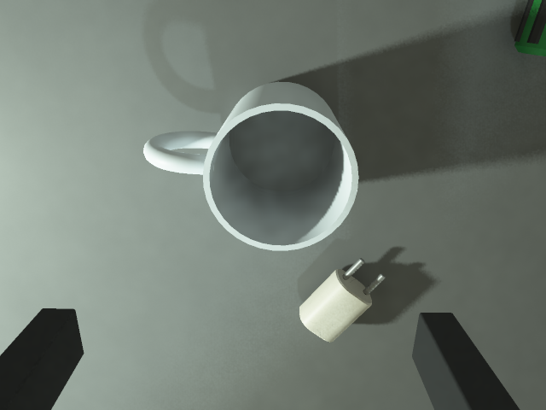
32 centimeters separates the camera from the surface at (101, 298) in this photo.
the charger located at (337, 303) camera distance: 28 centimeters
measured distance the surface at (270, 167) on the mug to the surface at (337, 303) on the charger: 10 centimeters
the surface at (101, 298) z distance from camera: 32 centimeters
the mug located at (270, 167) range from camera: 27 centimeters
